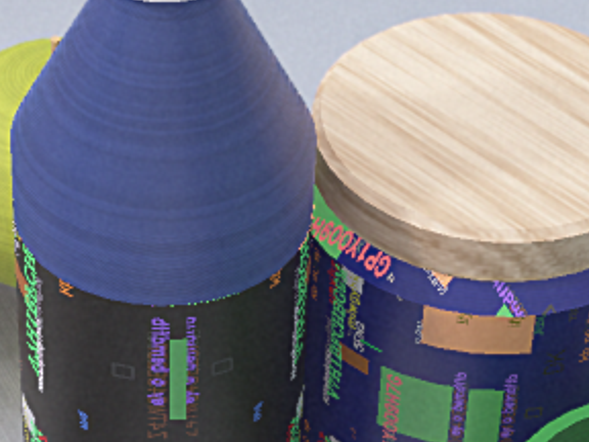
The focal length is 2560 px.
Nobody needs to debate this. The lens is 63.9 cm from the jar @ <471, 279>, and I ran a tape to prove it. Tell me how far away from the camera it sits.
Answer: 63.9 cm.
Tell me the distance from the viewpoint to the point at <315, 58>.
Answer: 240 cm.
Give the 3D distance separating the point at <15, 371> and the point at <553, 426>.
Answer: 22.9 cm.
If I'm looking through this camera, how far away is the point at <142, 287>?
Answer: 60.8 cm.
